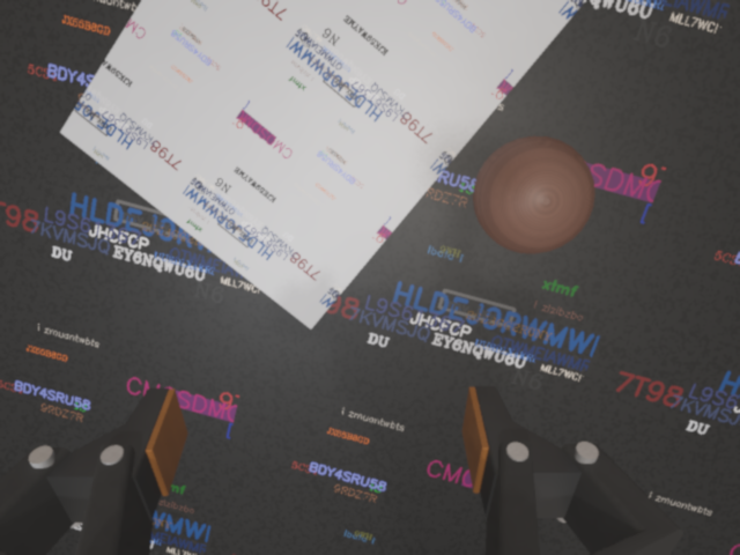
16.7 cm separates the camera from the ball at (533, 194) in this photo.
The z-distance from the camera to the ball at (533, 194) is 16.7 cm.
